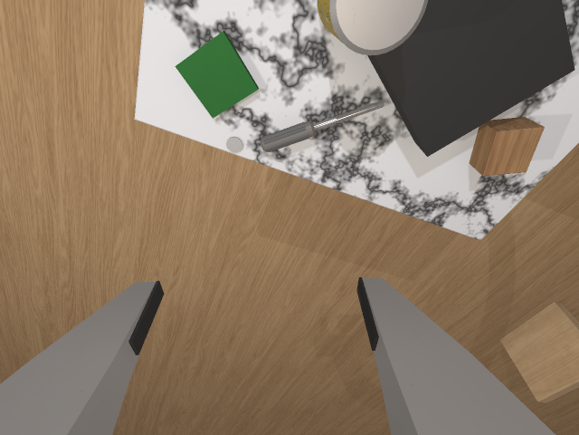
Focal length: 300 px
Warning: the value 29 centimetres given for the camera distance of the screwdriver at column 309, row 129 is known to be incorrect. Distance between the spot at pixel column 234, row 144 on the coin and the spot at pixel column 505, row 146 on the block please 32.1 centimetres
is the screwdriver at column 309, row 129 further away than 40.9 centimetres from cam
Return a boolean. False
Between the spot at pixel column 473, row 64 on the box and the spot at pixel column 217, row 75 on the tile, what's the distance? 25.9 centimetres
